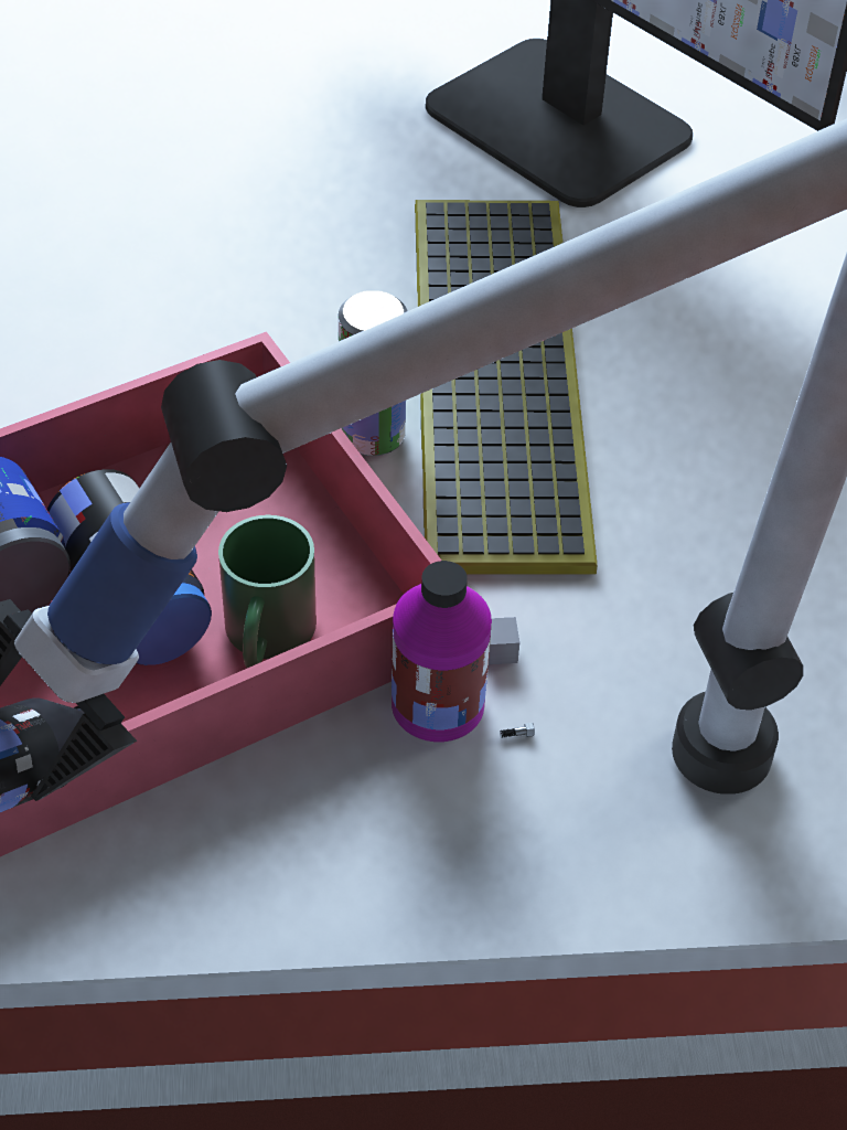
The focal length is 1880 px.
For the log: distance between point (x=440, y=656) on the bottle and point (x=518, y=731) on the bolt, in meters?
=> 0.11 m
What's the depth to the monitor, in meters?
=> 1.78 m
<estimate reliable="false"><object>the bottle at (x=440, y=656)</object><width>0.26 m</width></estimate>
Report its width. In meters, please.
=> 0.06 m
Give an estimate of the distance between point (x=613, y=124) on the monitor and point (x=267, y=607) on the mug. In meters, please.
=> 0.7 m
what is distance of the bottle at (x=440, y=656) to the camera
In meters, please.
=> 1.25 m
